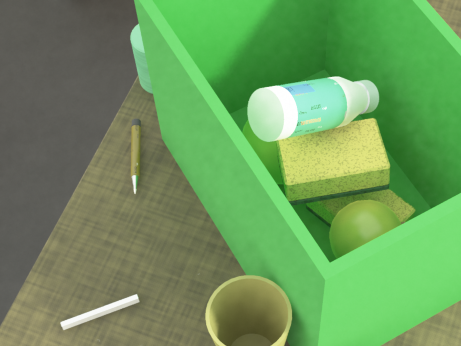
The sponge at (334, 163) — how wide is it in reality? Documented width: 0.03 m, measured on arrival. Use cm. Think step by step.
Actual span = 3.0 cm (given)
There's nothing to calculate: the width is 3.0 cm.
